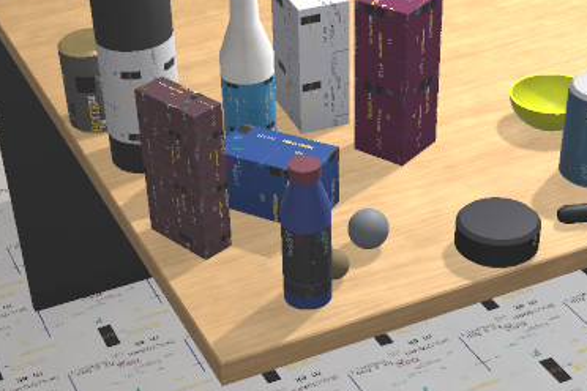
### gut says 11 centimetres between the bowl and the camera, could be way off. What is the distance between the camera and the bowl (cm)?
143.6 centimetres from the camera.

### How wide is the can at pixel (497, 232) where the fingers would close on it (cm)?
8.3 centimetres wide.

